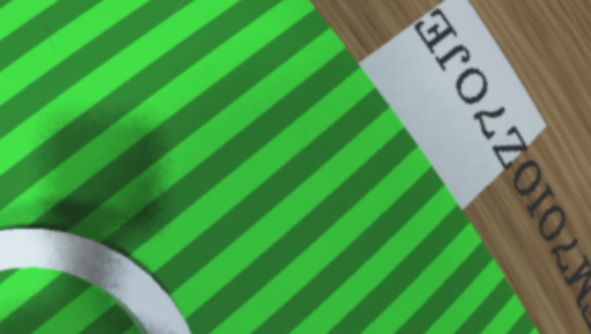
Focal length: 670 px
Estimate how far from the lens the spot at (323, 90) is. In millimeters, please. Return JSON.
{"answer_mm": 231}

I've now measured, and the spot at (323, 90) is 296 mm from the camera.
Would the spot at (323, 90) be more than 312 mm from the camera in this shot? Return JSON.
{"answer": false}

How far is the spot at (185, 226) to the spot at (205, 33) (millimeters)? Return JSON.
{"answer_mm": 83}

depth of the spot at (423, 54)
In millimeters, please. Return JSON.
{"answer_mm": 320}

